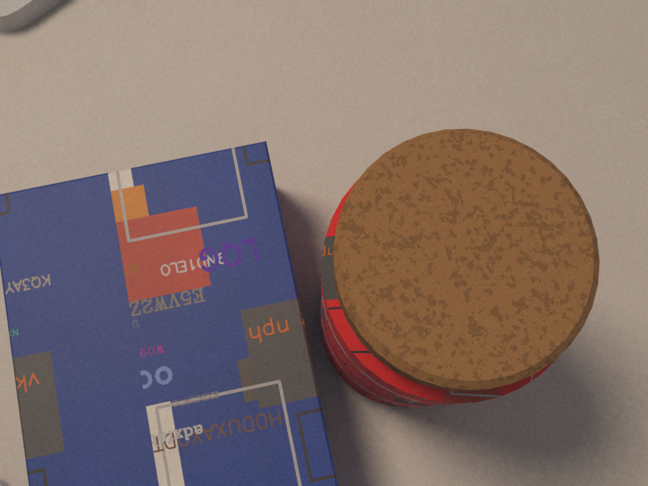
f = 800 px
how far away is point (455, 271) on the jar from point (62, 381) approximately 15 centimeters
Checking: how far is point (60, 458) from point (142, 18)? approximately 20 centimeters
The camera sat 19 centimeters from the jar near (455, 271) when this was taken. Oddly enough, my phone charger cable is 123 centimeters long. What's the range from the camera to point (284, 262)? approximately 28 centimeters
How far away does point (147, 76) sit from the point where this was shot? approximately 36 centimeters
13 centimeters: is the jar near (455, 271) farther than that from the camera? yep
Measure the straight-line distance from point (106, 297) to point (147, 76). approximately 12 centimeters
